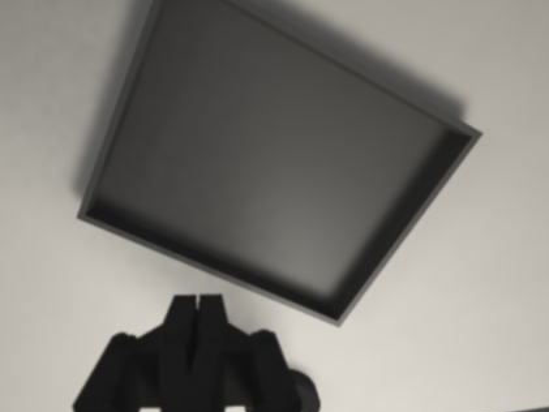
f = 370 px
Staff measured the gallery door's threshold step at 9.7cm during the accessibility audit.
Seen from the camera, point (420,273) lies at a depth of 41cm.
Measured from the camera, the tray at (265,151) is 34cm away.
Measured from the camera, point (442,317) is 43cm away.
